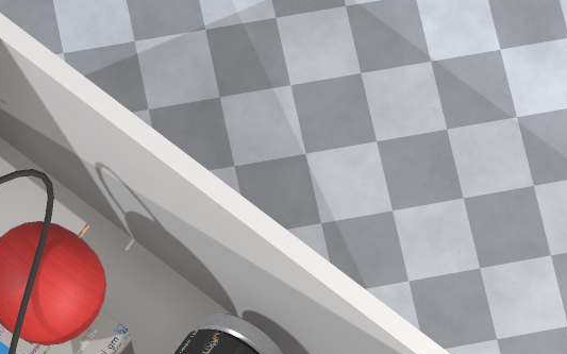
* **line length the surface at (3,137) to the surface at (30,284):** 0.2 meters
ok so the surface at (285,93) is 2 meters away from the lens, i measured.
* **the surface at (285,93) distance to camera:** 2 meters
